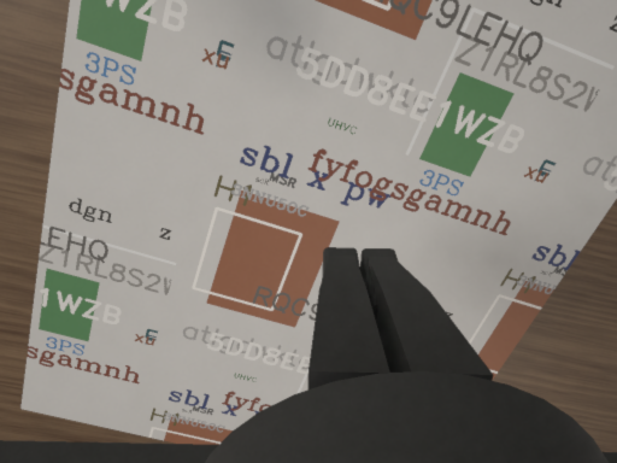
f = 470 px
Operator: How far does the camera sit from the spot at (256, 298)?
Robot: 7.9 inches
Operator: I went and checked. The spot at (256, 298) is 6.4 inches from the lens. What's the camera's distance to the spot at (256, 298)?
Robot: 6.4 inches
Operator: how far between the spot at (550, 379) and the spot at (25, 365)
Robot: 7.8 inches
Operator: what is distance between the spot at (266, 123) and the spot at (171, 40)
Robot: 1.3 inches
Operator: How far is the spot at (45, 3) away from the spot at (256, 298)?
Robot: 4.1 inches
